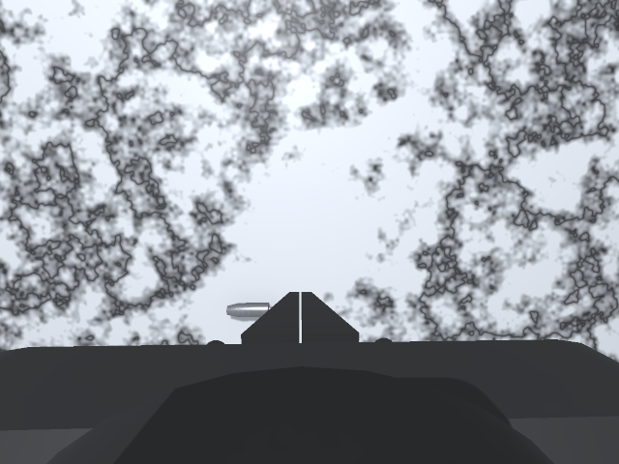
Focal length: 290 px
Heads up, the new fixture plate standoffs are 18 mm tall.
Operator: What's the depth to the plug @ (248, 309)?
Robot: Around 179 mm.
